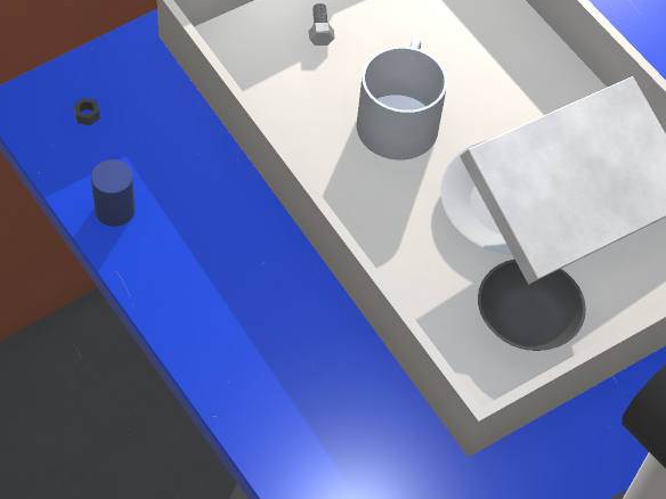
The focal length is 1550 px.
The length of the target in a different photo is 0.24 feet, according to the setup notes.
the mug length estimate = 0.4 feet
